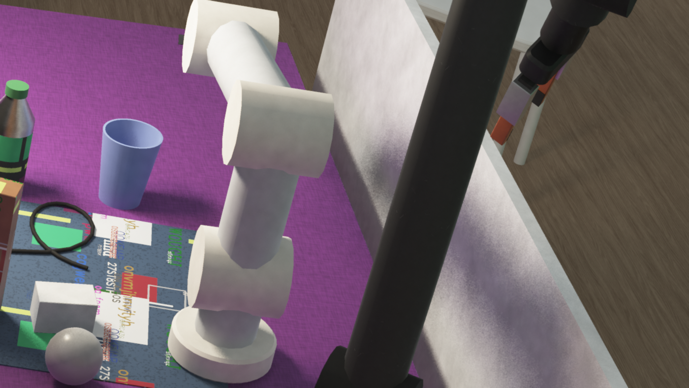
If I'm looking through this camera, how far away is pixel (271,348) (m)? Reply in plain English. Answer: In camera coordinates, pixel (271,348) has a depth of 2.3 m.
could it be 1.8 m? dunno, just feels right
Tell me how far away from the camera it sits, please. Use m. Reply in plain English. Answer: The depth at pixel (271,348) is 2.3 m.
